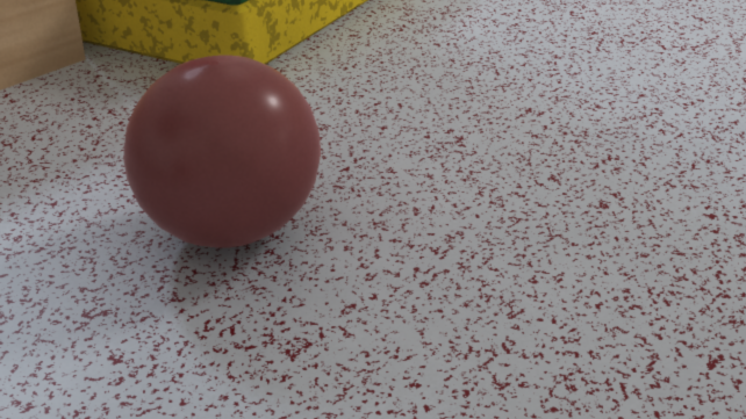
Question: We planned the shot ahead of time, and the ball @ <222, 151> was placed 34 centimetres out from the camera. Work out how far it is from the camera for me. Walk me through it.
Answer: Distance ≈ 34.0 cm (from the question)
So the depth is 34.0 cm.
